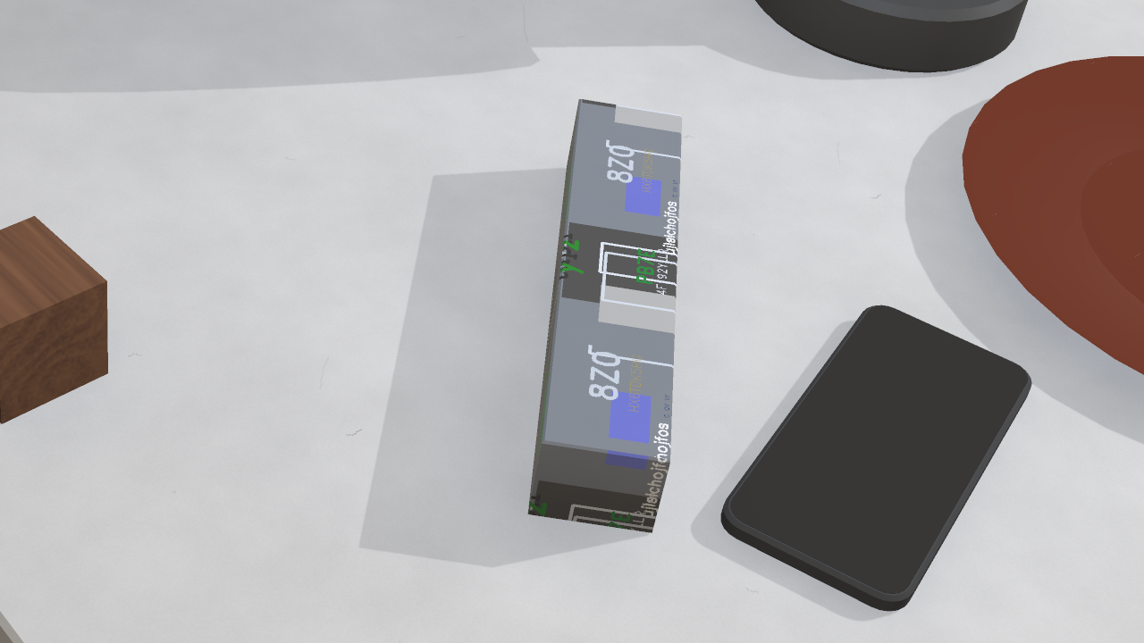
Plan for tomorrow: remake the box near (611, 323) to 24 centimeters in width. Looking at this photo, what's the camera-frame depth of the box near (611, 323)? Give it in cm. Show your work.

True span ≈ 4.4 cm
Opposite edges: (550, 308), (674, 322)
Span in pixels = √((674 − 550)² + (322 − 308)²) = 125 px
Focal length ≈ 1930 px
Distance from the camera = focal length × true span ÷ span in pixels = 1930 × 4.4 ÷ 125 = 67.9 cm
